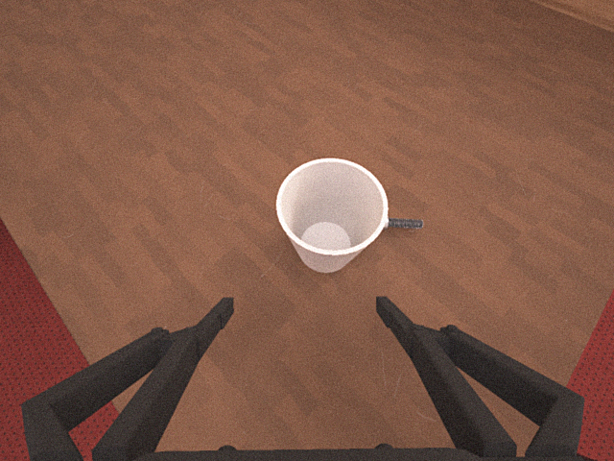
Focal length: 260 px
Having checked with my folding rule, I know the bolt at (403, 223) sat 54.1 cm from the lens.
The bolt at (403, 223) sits 54.1 cm from the camera.
